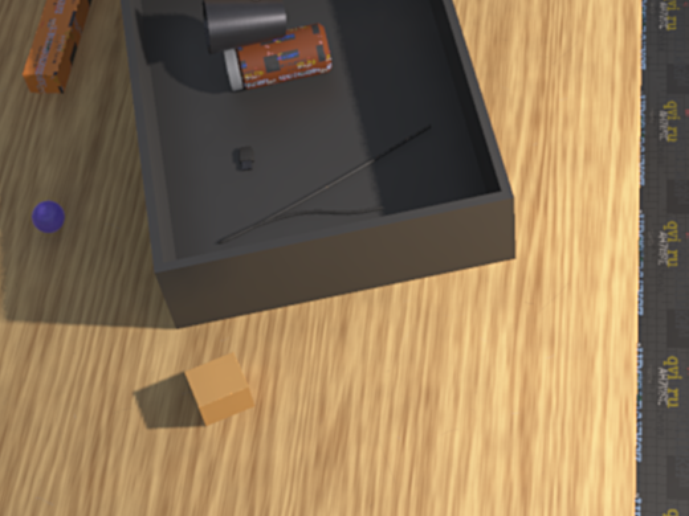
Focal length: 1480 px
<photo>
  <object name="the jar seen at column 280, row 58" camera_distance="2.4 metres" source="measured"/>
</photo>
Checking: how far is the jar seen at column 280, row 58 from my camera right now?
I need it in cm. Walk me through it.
Distance from the camera = 240.0 cm (your figure)
So the depth is 240.0 cm.
